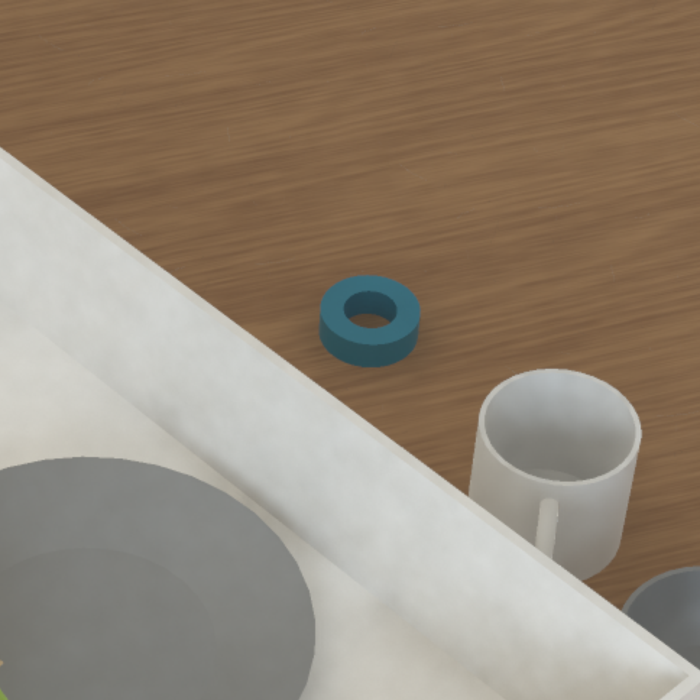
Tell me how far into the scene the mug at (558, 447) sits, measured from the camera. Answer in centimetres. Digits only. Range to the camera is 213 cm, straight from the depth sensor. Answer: 213
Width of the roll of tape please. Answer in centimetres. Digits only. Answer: 8
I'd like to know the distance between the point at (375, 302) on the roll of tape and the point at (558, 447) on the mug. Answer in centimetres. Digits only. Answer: 22
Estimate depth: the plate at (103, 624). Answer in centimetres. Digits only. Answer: 204
